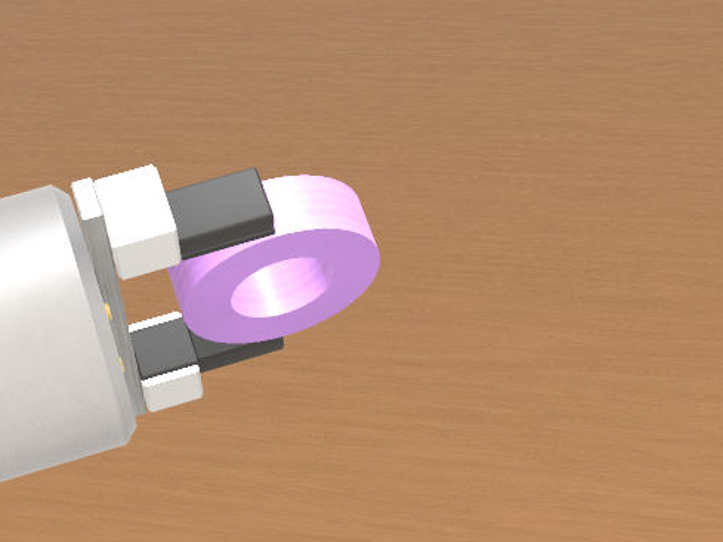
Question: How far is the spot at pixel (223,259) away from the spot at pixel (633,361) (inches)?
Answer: 75.5 in

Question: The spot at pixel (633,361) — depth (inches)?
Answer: 96.3 in

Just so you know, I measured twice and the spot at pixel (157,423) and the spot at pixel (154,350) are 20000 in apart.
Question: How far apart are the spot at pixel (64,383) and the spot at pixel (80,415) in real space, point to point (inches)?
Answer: 0.5 in

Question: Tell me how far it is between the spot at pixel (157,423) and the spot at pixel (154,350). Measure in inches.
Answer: That 20000 in doesn't fit this picture. I'd estimate 73.1 in.

